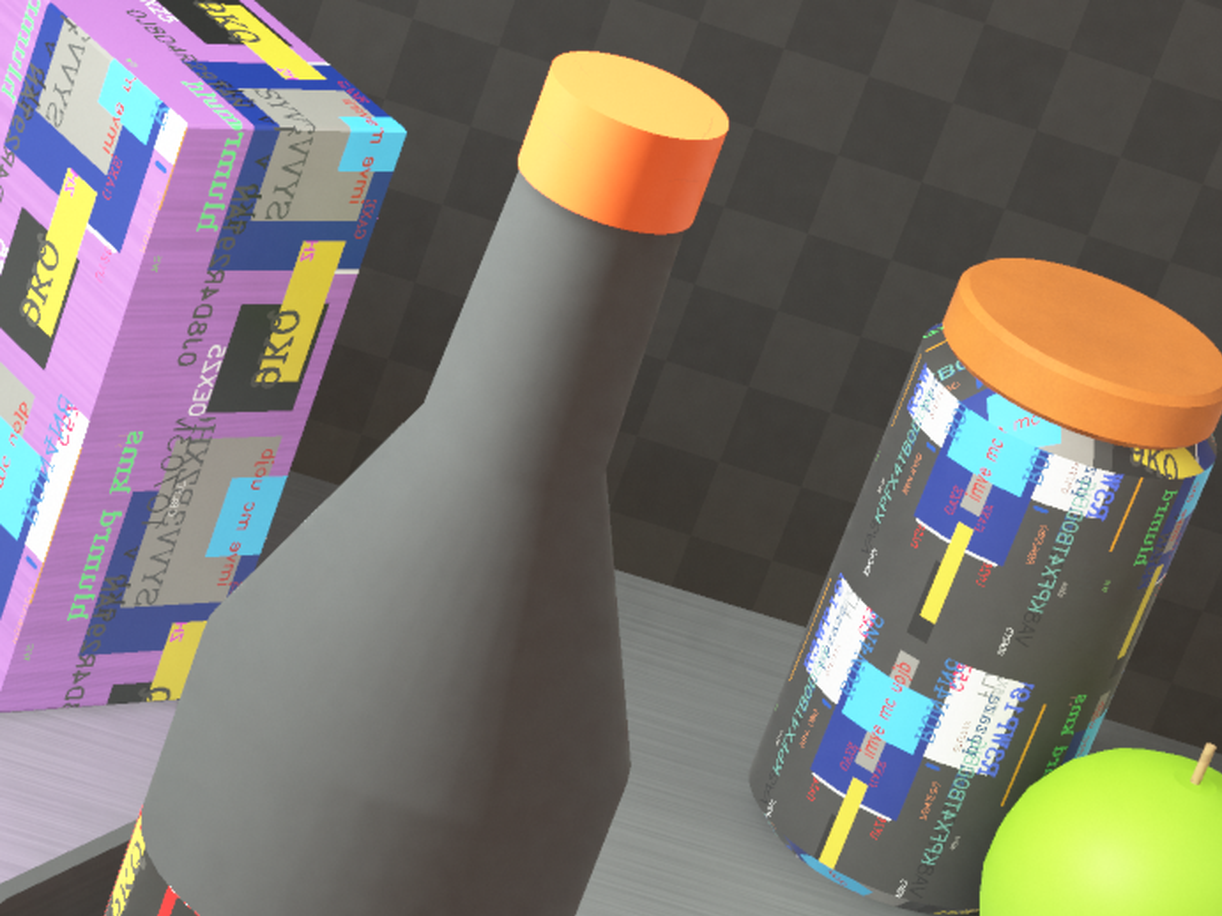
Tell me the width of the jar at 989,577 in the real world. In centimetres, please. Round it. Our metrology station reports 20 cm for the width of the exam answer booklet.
8 cm
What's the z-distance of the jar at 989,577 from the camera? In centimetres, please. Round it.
122 cm
